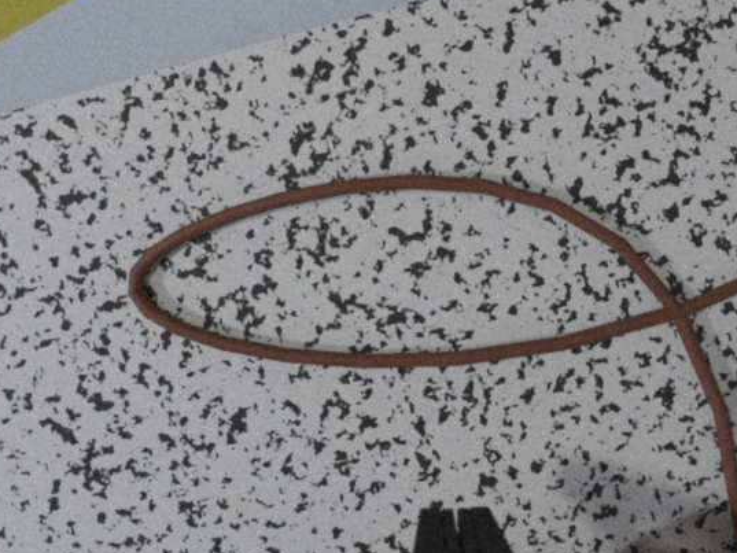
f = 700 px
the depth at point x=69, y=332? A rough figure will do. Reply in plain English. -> 0.23 m.
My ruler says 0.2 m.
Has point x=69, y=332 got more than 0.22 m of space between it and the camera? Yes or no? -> No
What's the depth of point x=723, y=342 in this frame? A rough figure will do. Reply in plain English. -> 0.2 m from the camera.
